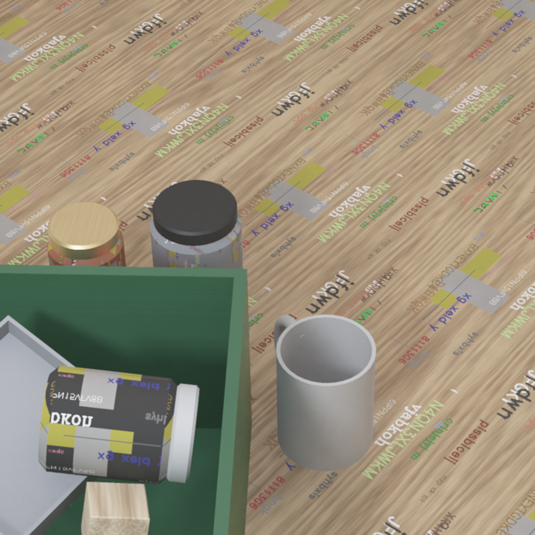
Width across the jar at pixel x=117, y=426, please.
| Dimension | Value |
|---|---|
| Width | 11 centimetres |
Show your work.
Real size = 11.0 cm (given)
Answer: 11.0 cm
